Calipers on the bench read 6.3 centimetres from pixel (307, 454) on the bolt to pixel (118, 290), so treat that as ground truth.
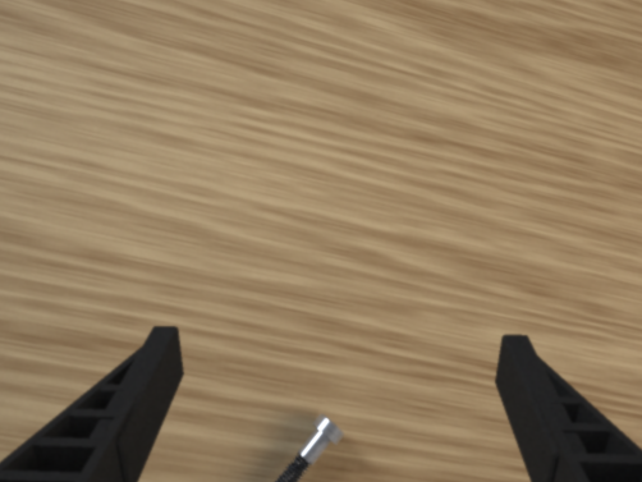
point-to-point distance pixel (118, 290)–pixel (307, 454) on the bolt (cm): 6.3
